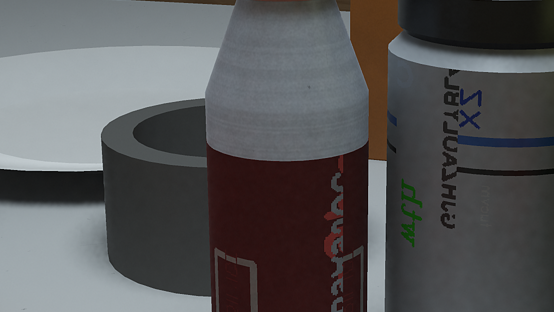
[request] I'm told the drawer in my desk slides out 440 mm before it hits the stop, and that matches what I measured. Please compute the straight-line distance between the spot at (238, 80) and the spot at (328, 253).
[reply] Approximately 53 mm
